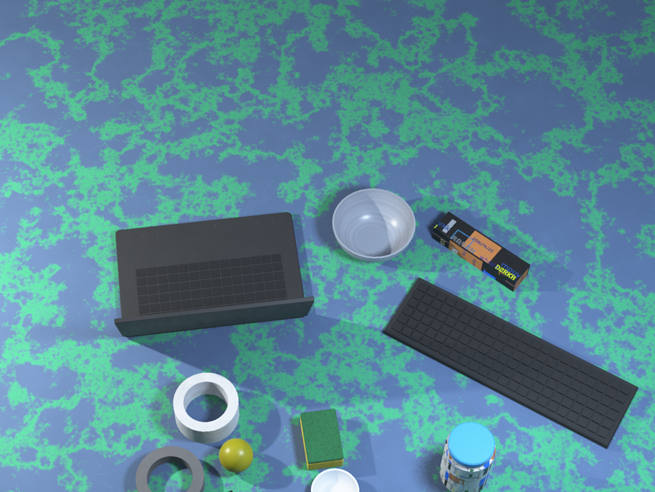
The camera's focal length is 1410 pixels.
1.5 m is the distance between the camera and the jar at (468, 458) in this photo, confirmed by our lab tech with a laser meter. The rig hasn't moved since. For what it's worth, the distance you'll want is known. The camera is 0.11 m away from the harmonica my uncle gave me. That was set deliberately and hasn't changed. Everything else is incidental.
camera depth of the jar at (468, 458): 1.5 m
